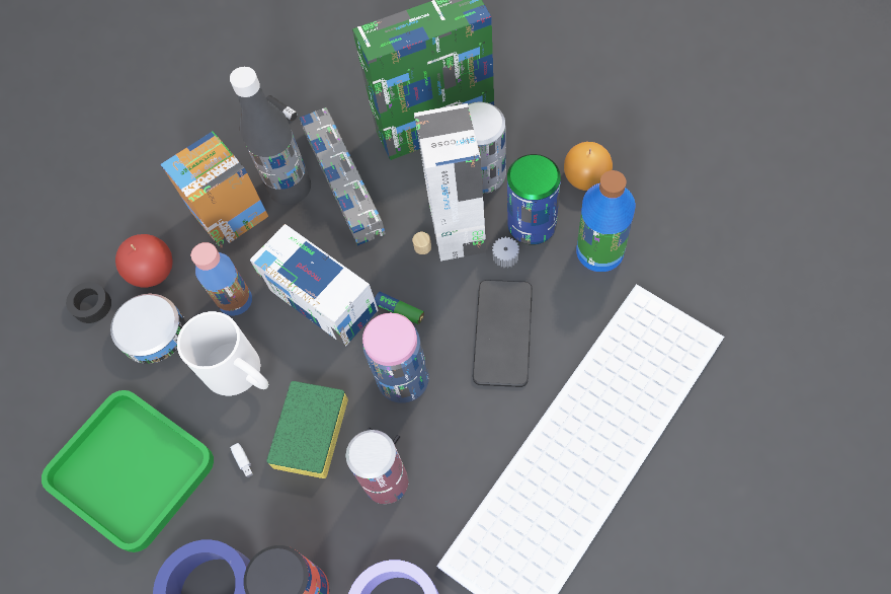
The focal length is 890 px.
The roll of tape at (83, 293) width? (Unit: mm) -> 57
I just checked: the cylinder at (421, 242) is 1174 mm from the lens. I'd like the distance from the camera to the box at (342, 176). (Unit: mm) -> 1197
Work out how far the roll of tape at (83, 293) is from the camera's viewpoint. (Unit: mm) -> 1163
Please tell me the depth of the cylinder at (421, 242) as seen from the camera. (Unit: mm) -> 1174
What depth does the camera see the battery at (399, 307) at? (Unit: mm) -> 1142
